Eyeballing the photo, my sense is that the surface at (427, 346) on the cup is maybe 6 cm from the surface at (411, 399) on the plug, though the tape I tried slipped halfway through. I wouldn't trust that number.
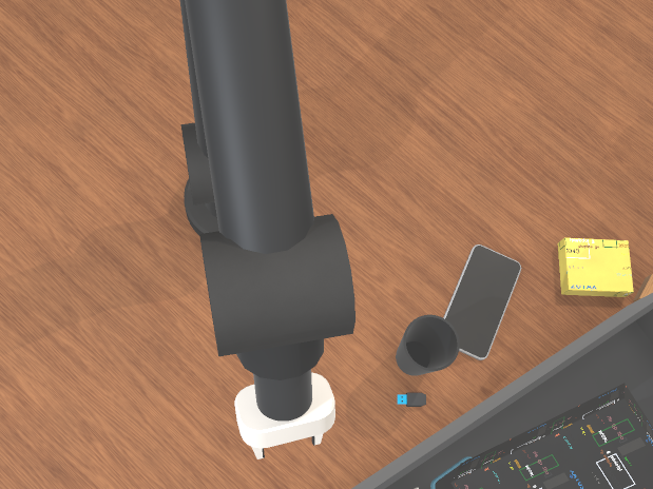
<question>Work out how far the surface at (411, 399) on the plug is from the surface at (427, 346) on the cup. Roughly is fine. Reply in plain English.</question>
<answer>Straight-line distance, the surface at (411, 399) on the plug to the surface at (427, 346) on the cup: 7 cm.</answer>
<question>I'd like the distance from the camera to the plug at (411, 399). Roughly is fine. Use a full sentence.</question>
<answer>The z-distance from the camera to the plug at (411, 399) is 106 cm.</answer>
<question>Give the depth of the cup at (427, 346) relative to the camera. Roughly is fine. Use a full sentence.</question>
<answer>Measured from the camera, the cup at (427, 346) is 108 cm away.</answer>
